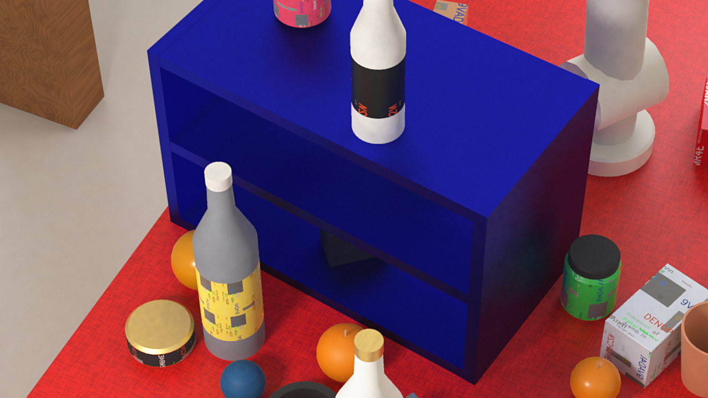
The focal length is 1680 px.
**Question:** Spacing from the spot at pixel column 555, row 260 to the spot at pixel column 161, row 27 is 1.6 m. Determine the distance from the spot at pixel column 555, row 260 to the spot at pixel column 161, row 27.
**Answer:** 1.6 m

